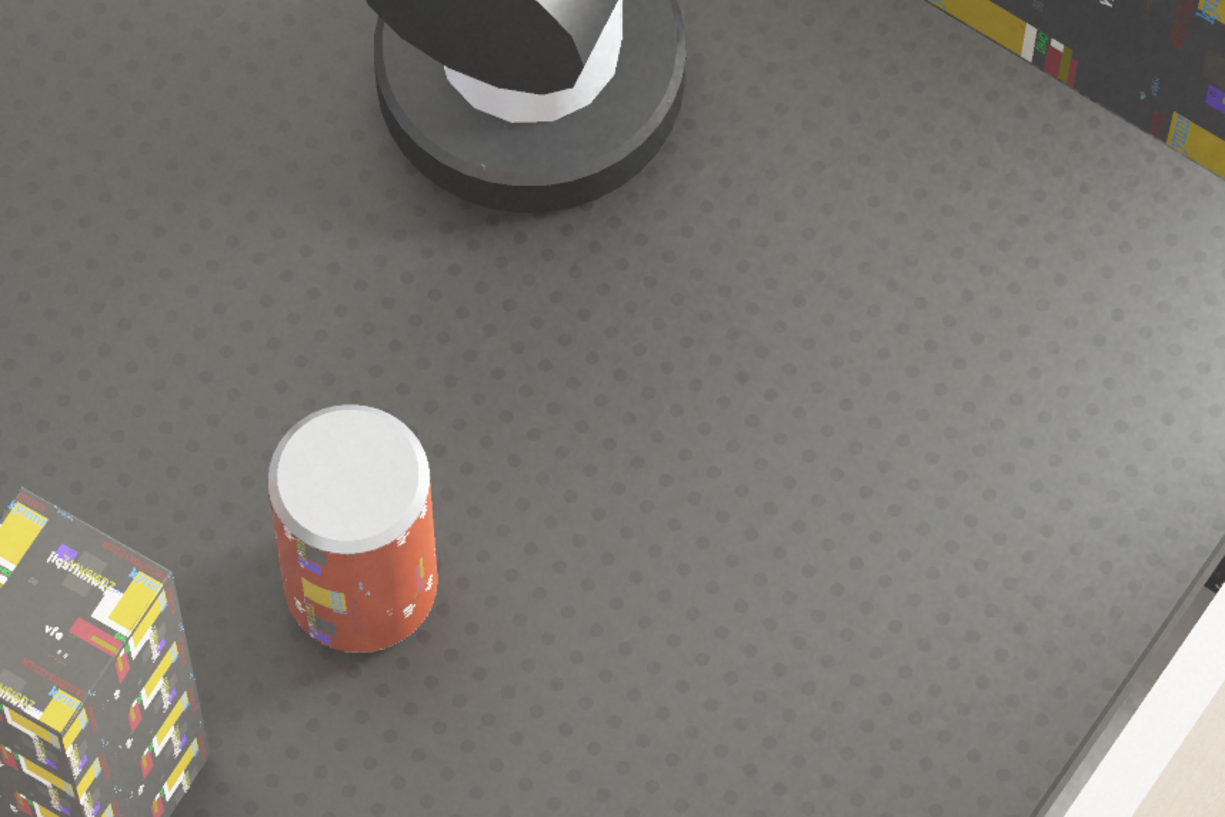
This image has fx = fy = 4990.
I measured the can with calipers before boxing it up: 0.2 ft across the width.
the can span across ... 0.2 ft
